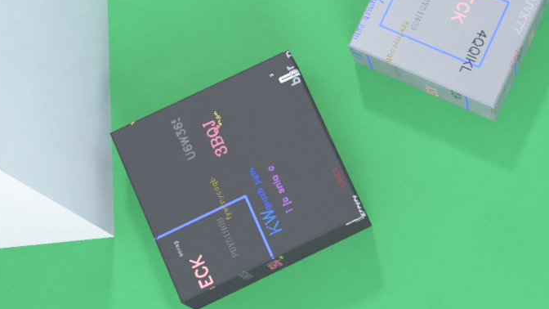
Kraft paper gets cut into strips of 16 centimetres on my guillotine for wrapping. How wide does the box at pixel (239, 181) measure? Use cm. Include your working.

Distance from the camera ~ 60.7 cm
Edges: (148, 224), (331, 138)
Apparent size = sqrt((331 - 148)**2 + (224 - 138)**2) = 202 px
Focal length ~ 1510 px
Actual size = distance from the camera * apparent size / focal length = 60.7 * 202 / 1510 = 8.1 cm
